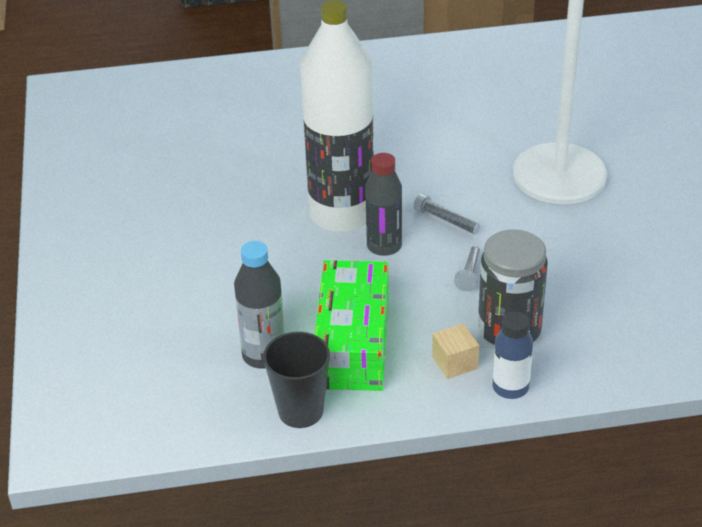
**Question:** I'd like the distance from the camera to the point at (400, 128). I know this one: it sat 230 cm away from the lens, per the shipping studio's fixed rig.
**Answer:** 230 cm.

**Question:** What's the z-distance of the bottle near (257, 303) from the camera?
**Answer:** About 180 cm.

